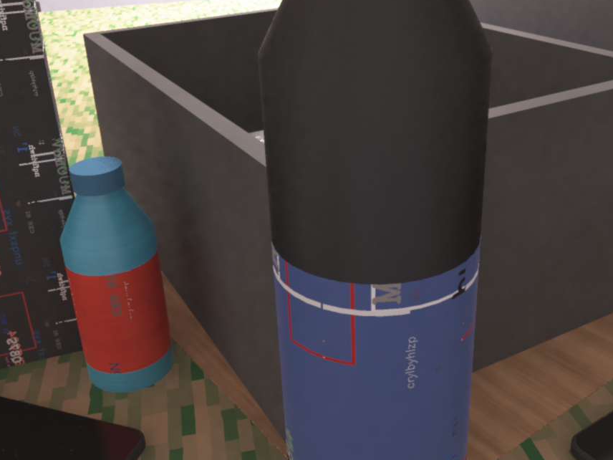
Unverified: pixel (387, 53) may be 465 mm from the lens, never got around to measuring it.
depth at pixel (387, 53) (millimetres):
229
